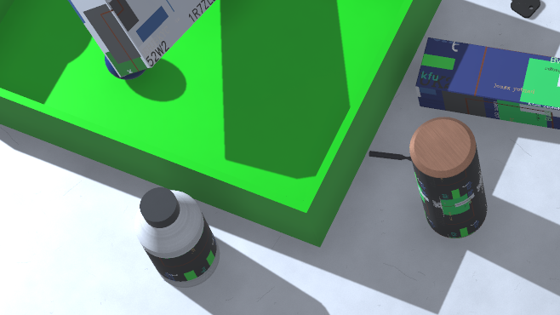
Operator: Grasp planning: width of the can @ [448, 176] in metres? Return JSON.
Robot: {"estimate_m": 0.05}
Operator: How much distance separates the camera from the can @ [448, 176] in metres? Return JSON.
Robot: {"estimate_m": 1.45}
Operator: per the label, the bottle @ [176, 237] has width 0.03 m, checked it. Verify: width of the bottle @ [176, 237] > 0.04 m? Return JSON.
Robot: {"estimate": false}
